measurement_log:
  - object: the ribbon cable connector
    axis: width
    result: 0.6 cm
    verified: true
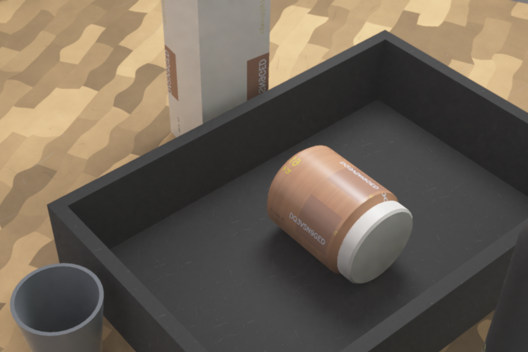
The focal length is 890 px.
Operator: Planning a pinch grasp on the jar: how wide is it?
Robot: Maybe 7.6 cm.
